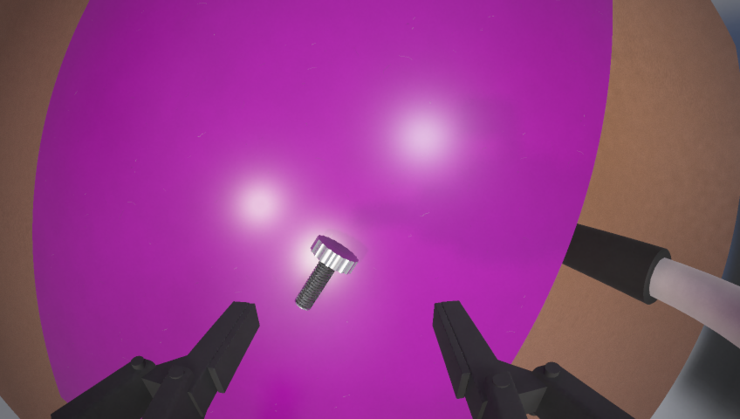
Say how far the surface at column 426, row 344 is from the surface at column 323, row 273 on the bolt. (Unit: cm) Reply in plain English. My estimate is 13.5 cm.
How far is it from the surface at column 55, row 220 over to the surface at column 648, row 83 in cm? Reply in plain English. Estimated: 255 cm.
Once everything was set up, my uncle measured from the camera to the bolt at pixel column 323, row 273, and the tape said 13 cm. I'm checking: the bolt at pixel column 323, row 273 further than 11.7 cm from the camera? yep
